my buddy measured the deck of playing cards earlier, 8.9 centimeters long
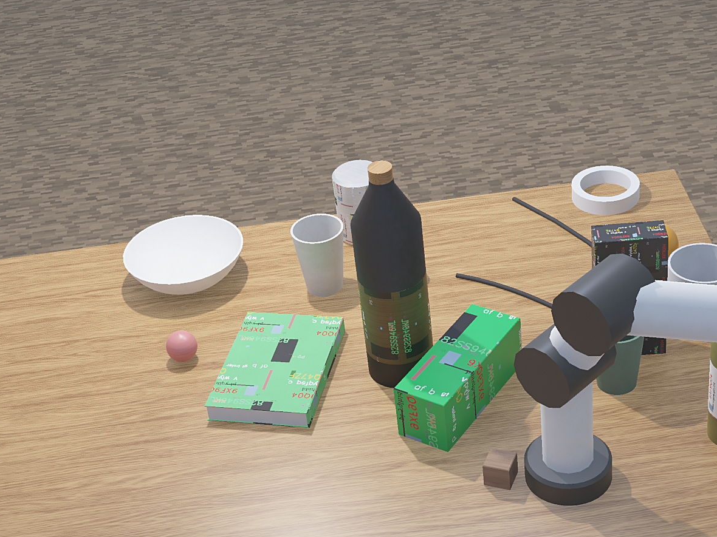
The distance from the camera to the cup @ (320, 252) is 205 centimeters.
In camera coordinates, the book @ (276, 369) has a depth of 194 centimeters.
